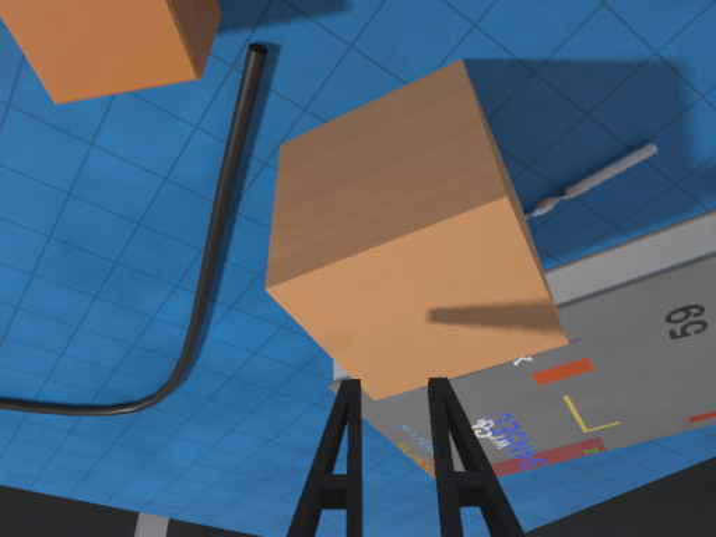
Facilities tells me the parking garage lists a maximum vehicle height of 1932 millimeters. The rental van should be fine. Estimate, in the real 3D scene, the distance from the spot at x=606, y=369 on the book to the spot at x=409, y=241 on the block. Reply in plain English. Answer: Straight-line distance, the spot at x=606, y=369 on the book to the spot at x=409, y=241 on the block: 148 millimeters.
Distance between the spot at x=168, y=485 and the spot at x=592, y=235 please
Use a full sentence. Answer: A string stretched from the spot at x=168, y=485 to the spot at x=592, y=235 would measure 281 millimeters.
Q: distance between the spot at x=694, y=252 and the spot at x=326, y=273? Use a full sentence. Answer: The distance from the spot at x=694, y=252 to the spot at x=326, y=273 is 134 millimeters.
